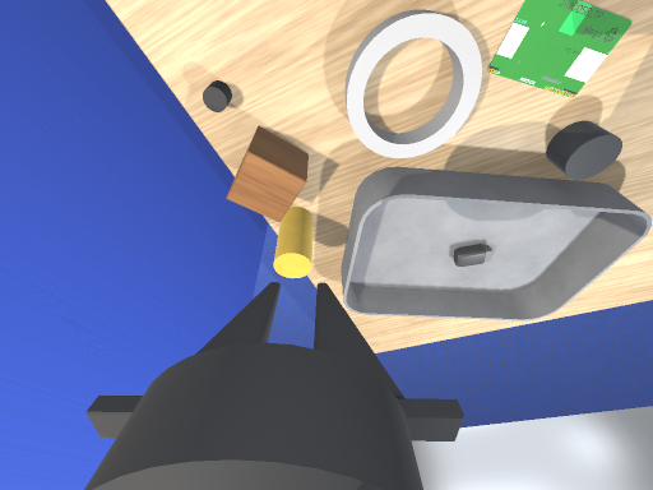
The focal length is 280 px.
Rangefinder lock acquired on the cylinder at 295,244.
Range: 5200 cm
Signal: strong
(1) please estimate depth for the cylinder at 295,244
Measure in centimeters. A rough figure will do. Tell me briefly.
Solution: 5200 cm can't be right. It looks like about 28 cm.
